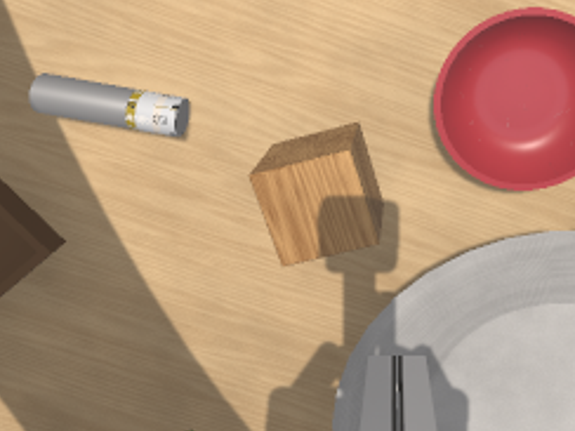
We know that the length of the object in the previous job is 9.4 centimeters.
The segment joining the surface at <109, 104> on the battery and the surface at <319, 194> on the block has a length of 10.3 centimeters.
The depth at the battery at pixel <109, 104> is 25.5 centimeters.
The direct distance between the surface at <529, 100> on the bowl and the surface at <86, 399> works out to 29.2 centimeters.
